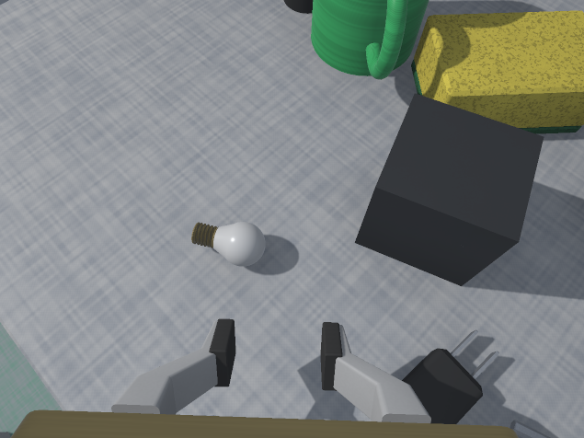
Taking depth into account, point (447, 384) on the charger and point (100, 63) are 0.286 metres apart.
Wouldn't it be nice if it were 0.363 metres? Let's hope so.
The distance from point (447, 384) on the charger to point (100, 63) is 0.286 metres.
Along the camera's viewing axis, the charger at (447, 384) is 0.19 metres out.
